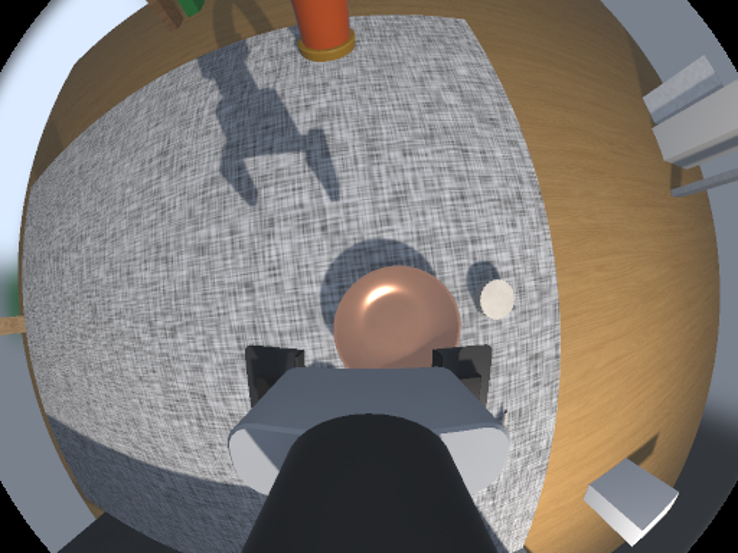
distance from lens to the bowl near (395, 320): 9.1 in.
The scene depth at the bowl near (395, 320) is 9.1 in.
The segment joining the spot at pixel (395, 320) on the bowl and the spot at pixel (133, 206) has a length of 14 in.
